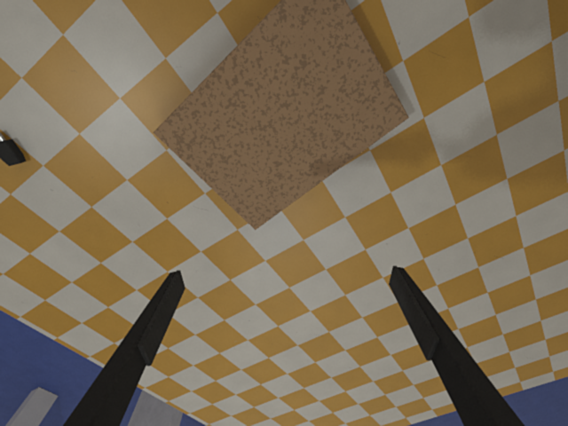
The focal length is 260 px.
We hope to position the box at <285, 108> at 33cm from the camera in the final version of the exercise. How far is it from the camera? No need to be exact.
around 19cm
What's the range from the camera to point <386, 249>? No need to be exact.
around 28cm
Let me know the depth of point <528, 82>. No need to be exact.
around 21cm
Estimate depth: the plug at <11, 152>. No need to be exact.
around 21cm
